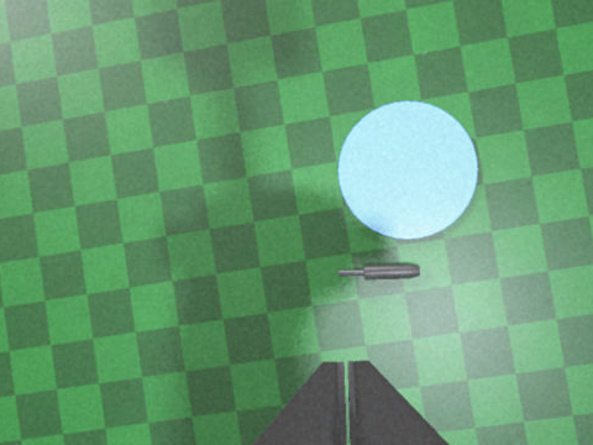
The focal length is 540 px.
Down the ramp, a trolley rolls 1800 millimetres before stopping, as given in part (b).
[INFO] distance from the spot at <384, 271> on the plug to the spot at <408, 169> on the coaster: 71 millimetres
